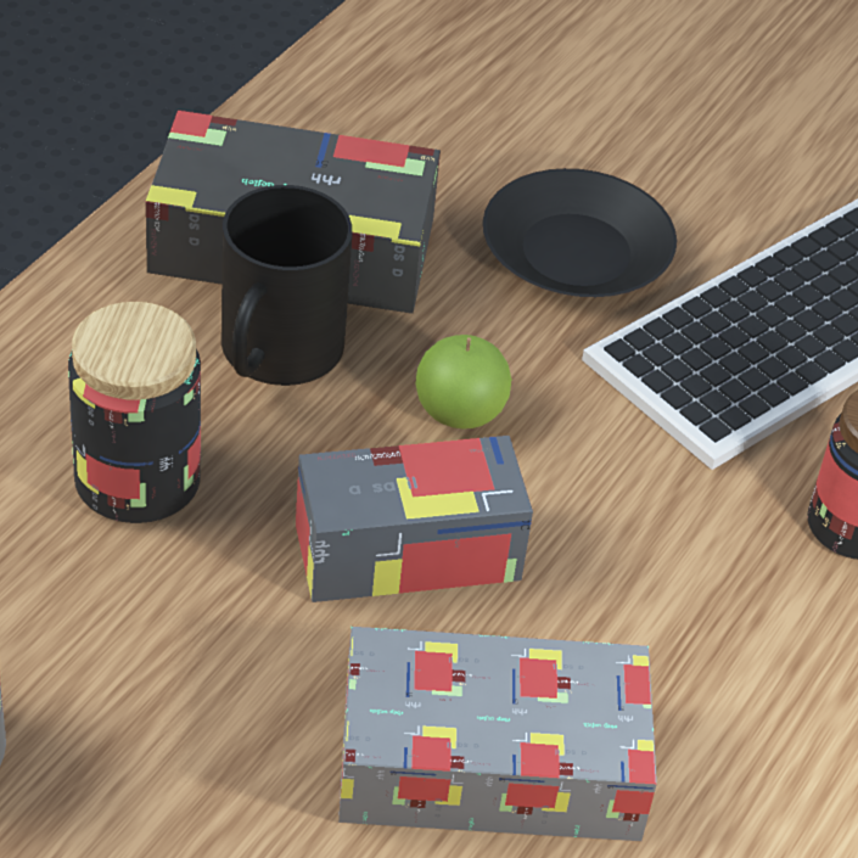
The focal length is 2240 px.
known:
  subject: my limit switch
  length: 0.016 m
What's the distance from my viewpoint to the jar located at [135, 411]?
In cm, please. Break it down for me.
Actual size: about 14.2 cm
Edges: (134, 302), (134, 522)
Size in pixels = 522 - 302 = 220 px
Distance = focal length * actual size / size in pixels = 2240 * 14.2 / 220 = 144.6 cm
